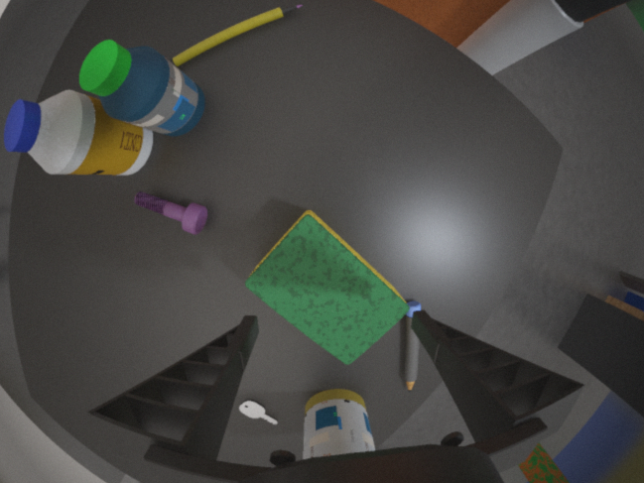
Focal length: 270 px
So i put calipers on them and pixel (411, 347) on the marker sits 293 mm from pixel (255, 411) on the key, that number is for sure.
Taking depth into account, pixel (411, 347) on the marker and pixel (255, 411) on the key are 293 mm apart.
